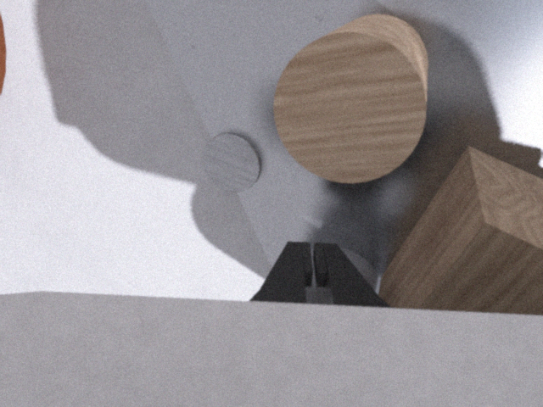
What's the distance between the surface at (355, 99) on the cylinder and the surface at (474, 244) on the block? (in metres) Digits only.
0.033
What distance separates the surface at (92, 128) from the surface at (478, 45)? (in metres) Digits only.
0.117
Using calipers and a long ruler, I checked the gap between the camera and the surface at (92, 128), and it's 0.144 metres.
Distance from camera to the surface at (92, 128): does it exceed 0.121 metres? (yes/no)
yes
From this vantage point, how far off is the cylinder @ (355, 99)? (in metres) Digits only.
0.071
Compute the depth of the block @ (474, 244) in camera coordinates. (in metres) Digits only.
0.076
